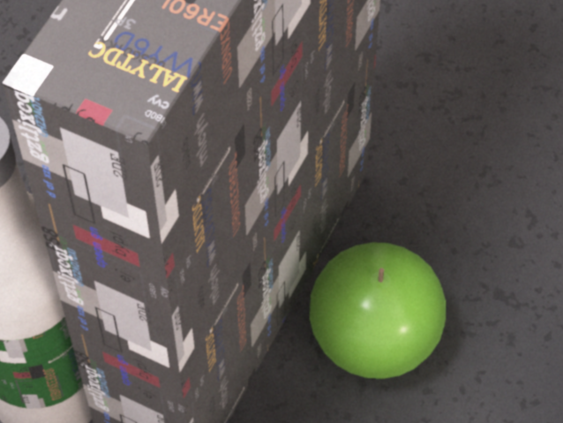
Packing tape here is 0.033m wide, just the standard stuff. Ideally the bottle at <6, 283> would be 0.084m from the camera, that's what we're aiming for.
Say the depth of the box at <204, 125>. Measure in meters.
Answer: Around 0.572m.
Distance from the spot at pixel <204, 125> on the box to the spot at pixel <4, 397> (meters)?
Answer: I'd say 0.247m.
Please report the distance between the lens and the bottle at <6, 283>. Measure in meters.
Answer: 0.668m, roughly.
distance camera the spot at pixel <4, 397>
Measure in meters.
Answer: Estimated at 0.76m.
